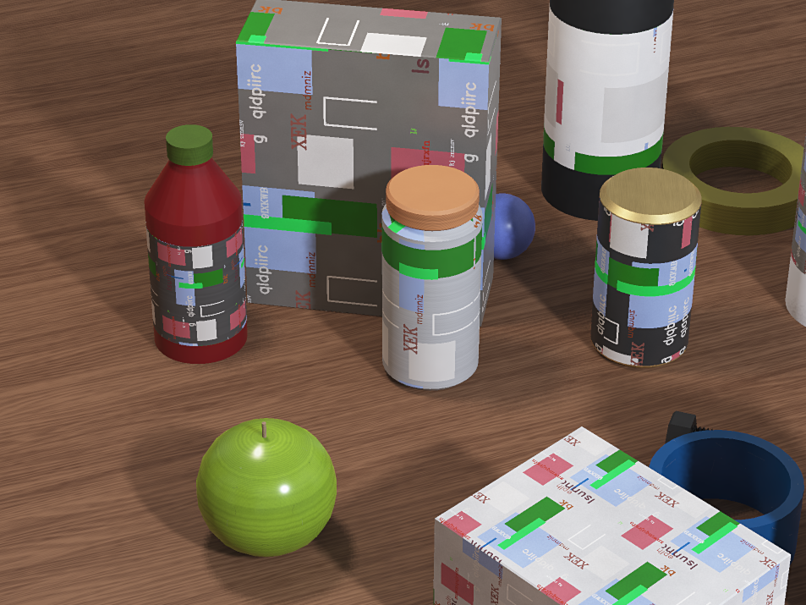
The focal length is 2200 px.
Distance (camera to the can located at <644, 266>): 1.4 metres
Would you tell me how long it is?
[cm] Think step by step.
Depth ≈ 140.0 cm (given)
Edge pixels: (636, 367), (653, 168)
Size in the image = √((653 - 636)² + (367 - 168)²) = 200 px
Actual size = depth · size in the image / focal length = 140.0 · 200 / 2200 = 12.7 cm
